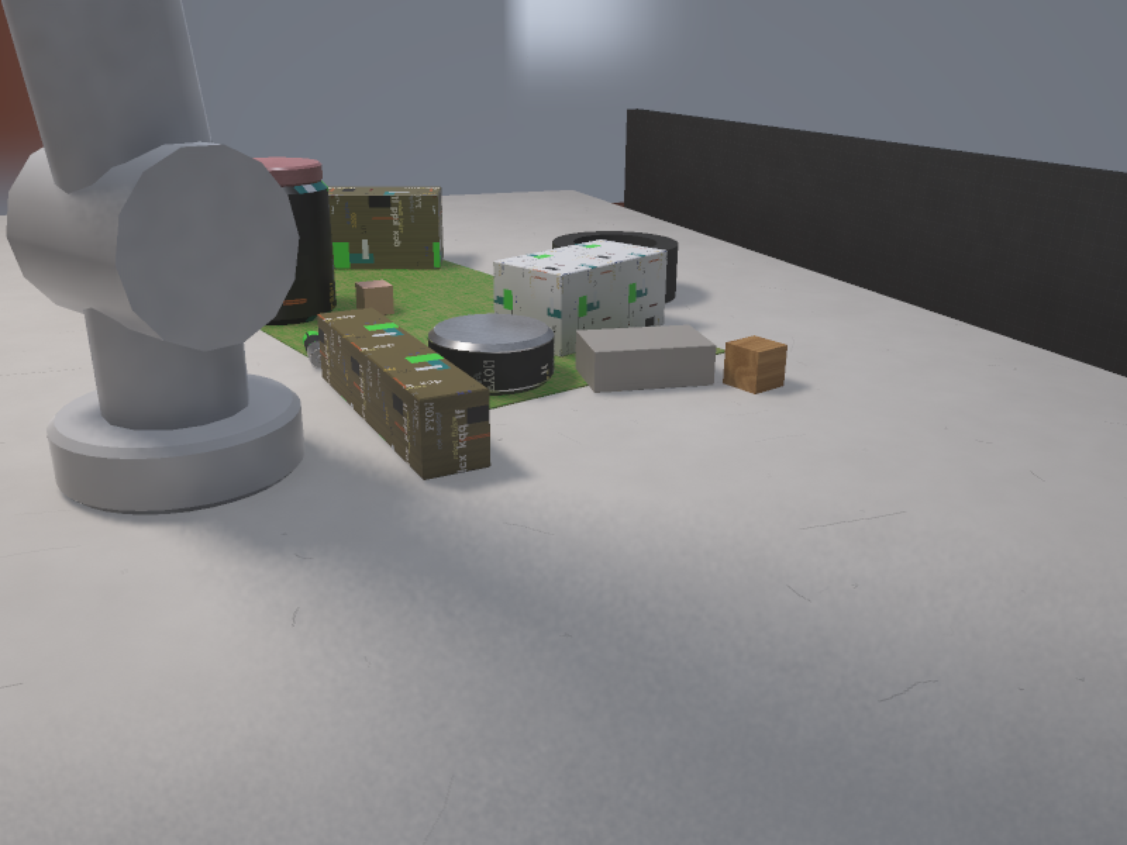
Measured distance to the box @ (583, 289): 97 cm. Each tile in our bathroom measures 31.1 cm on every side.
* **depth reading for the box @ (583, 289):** 97 cm.
